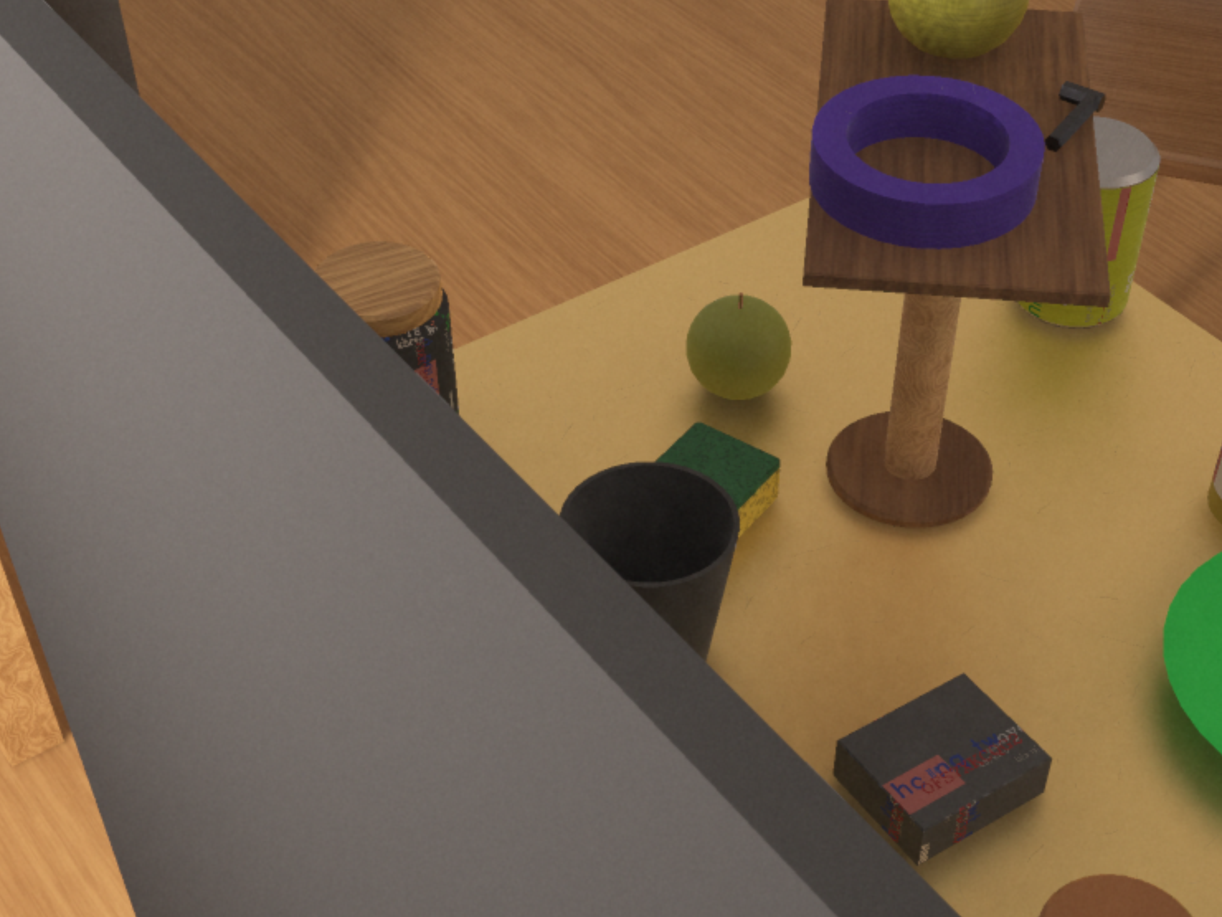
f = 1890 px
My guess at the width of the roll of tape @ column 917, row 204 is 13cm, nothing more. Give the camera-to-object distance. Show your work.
Actual span ≈ 10.4 cm
Opposite edges: (811, 148), (1039, 176)
Apparent span = sqrt((1039 - 811)^2 + (176 - 148)^2) = 230 px
Distance = focal length * actual span / apparent span = 1890 * 10.4 / 230 = 85.5 cm
